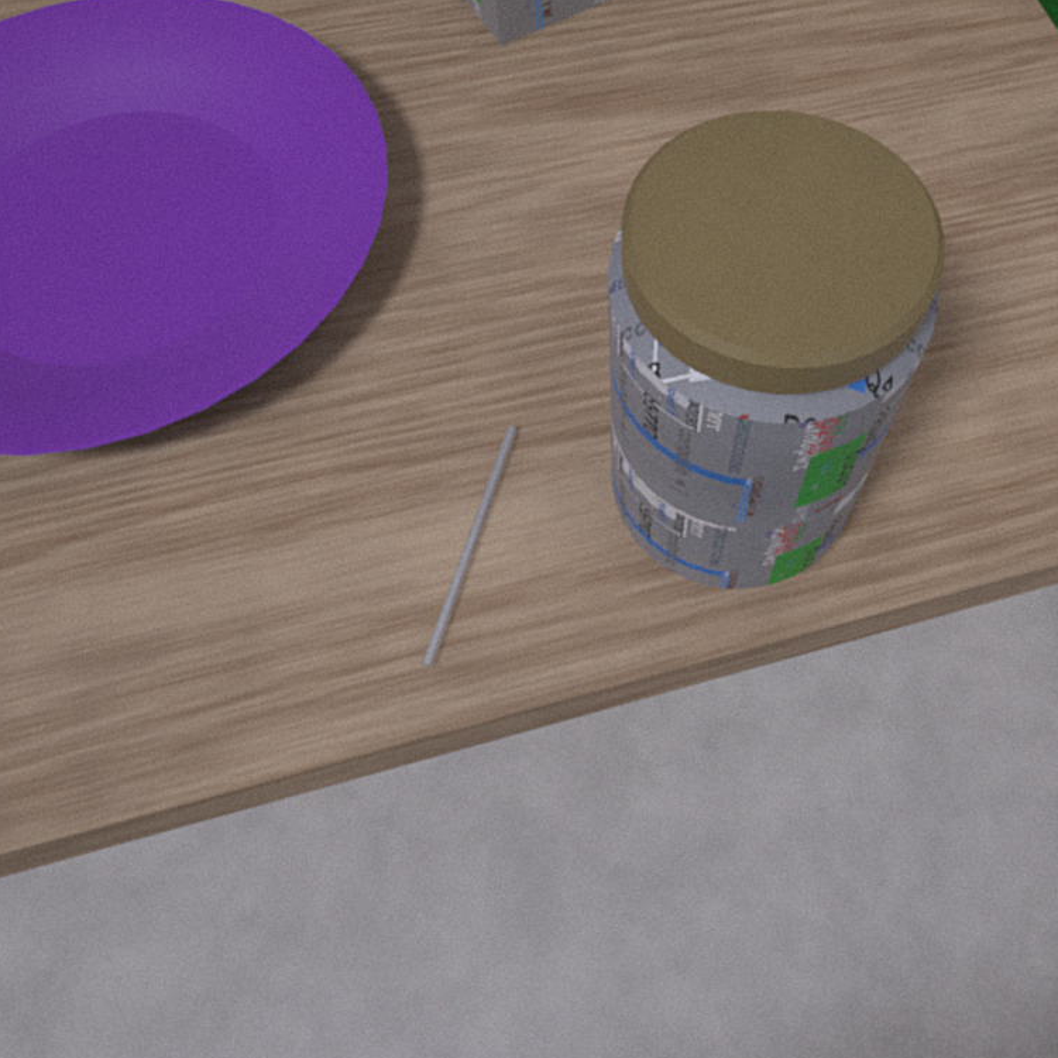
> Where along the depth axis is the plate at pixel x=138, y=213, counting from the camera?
~39.5 centimeters.
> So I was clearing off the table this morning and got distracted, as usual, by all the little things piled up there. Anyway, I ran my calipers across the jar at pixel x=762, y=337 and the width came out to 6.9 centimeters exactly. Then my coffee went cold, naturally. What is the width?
6.9 centimeters.
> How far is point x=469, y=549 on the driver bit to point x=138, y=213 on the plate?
~18.5 centimeters.
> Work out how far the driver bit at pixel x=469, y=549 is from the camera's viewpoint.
~33.6 centimeters.
